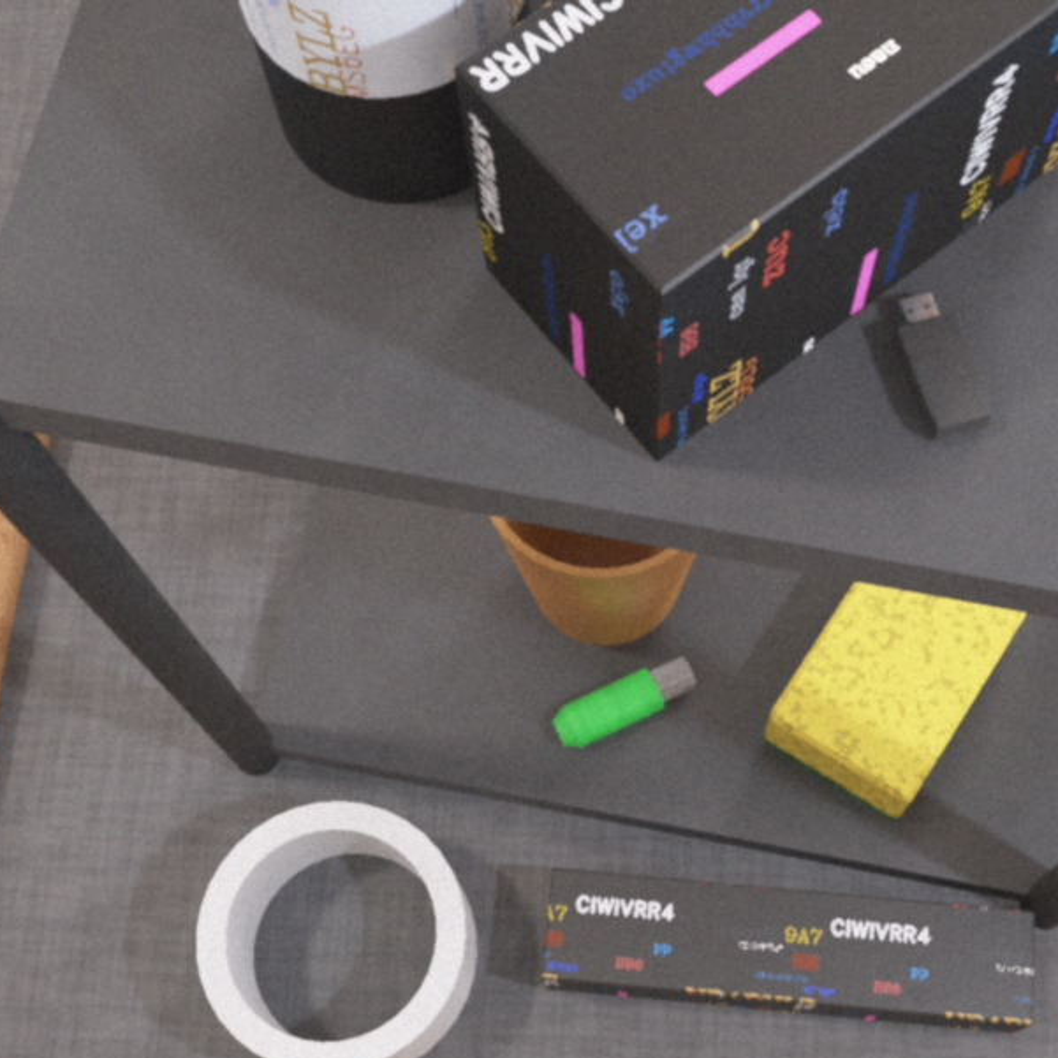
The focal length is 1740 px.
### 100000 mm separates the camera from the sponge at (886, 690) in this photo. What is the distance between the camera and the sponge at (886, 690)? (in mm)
100000 mm can't be right. It looks like about 638 mm.

